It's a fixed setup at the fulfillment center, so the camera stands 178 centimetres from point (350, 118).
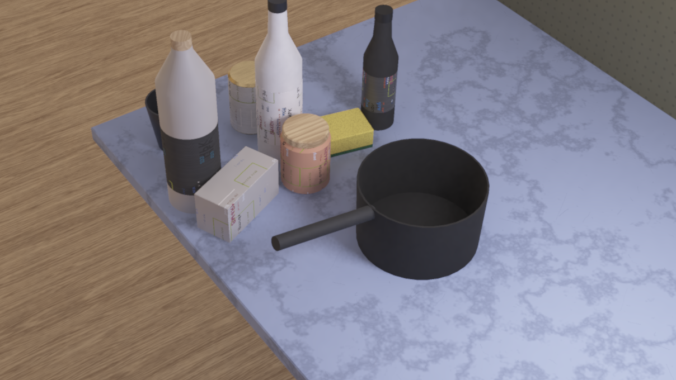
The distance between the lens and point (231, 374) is 248 centimetres.
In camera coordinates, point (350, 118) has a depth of 178 centimetres.
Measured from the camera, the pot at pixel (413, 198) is 169 centimetres away.
